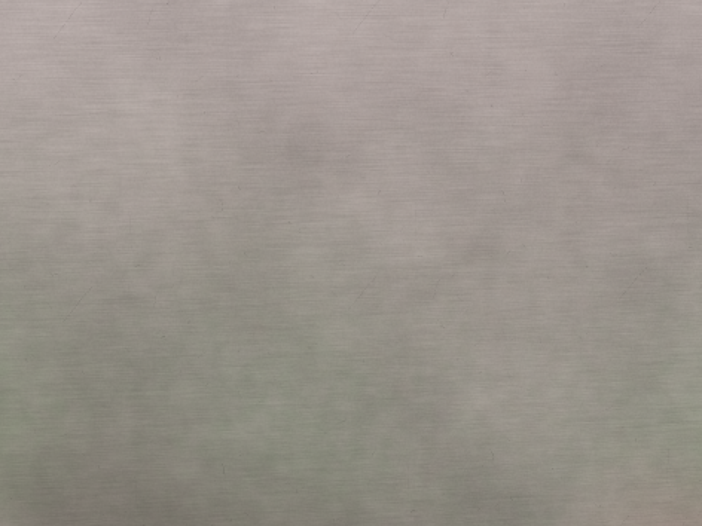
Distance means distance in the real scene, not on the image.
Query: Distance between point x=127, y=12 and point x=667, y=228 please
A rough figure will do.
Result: They're about 20 centimetres apart.
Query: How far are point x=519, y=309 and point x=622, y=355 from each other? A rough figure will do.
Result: That's roughly 4 centimetres.
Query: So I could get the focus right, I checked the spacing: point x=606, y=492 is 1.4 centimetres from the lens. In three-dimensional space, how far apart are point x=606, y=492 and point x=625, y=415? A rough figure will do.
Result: Approximately 3 centimetres.
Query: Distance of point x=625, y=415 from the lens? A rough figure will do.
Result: 51 centimetres or so.
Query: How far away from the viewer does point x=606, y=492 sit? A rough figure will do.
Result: Roughly 52 centimetres. The 1.4 centimetres figure must have the wrong number or unit.
